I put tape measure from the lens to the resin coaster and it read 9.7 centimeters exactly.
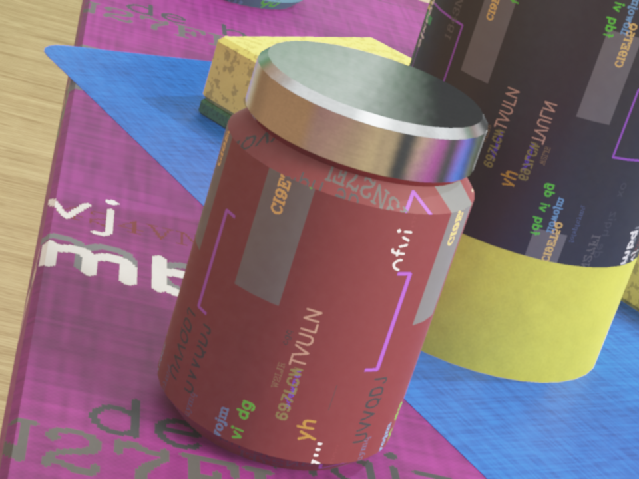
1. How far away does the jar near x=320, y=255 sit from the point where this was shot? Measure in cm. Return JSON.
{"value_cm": 37.7}
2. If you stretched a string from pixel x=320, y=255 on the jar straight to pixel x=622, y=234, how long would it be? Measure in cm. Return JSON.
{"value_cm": 14.3}
